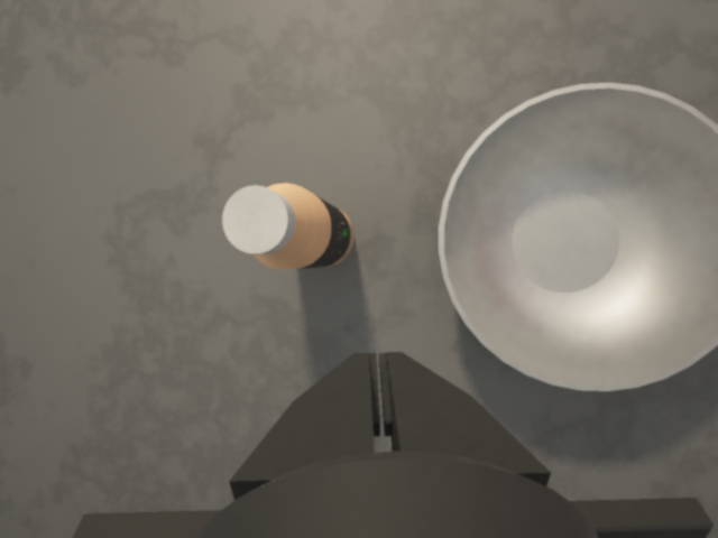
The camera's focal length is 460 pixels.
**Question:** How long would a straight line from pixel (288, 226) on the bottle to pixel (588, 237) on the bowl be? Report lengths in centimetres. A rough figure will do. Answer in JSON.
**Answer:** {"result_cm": 21}

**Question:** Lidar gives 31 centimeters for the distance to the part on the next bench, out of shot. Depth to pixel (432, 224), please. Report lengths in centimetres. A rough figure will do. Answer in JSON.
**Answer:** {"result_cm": 33}

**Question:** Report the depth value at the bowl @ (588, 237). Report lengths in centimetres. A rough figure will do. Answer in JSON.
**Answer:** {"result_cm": 31}

